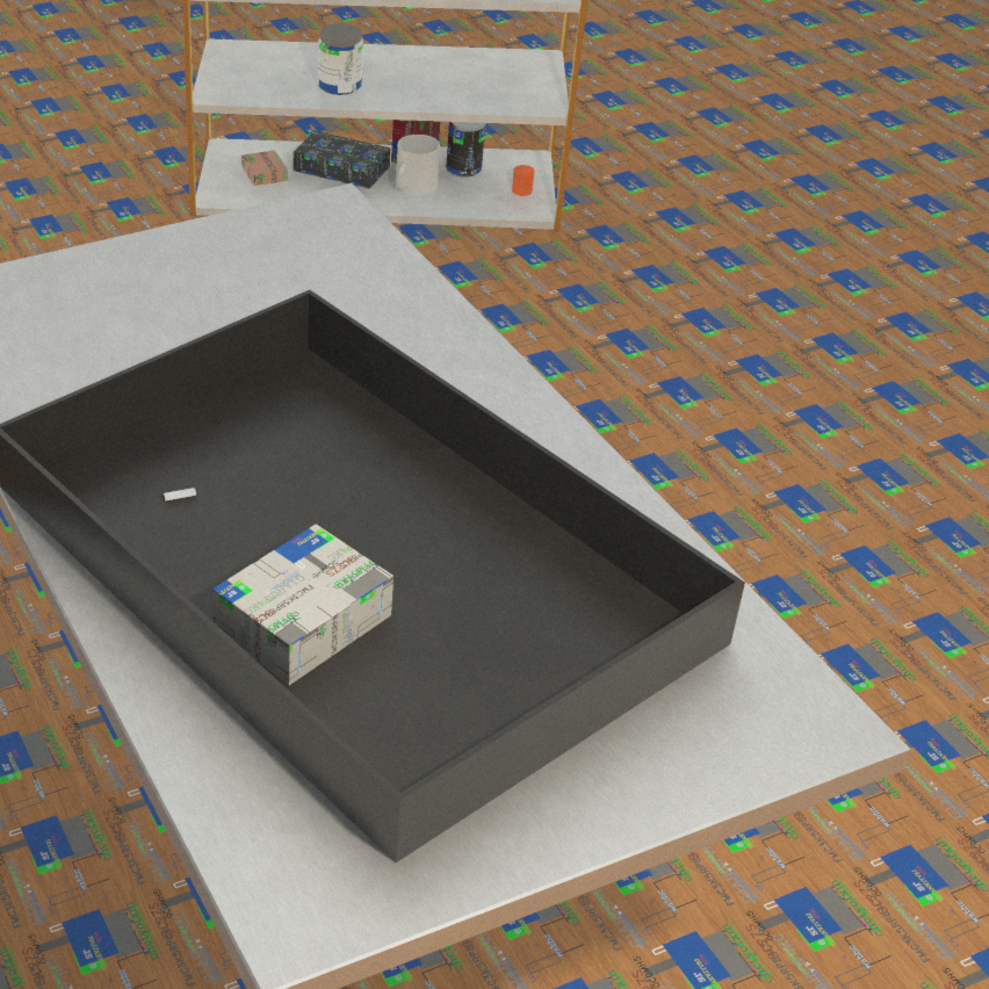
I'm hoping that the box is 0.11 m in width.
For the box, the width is 0.14 m.
